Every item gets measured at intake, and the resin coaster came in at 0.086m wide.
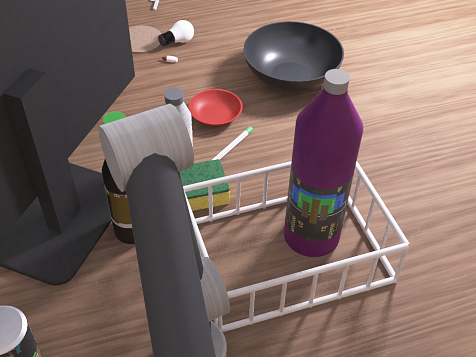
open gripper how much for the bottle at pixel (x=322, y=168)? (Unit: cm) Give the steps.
Distance: about 85.2 cm
Opposite edges: (292, 156), (354, 169)
Apparent size = sqrt((354 - 292)^2 + (169 - 156)^2) = 63 px
Focal length: about 640 px
Actual size = distance * apparent size / focal length = 85.2 * 63 / 640 = 8.4 cm
